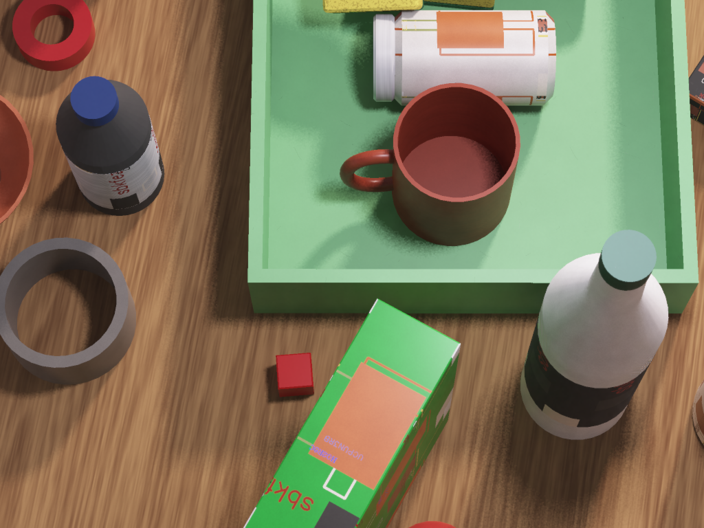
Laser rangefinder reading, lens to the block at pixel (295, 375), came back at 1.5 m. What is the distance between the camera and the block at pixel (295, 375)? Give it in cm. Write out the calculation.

Depth = 150.0 cm (given)
No estimate is needed, so the answer is 150.0 cm.
